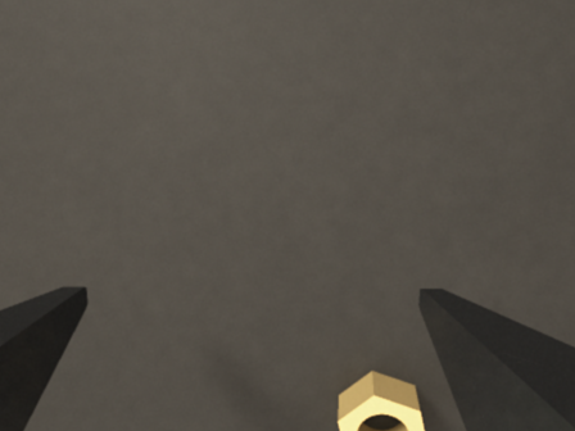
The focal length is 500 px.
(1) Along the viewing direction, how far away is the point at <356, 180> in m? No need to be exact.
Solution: 0.12 m
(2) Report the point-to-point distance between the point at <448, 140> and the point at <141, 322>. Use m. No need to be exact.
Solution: 0.09 m
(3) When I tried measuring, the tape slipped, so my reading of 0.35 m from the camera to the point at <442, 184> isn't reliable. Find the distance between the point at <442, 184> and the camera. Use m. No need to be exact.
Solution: 0.11 m
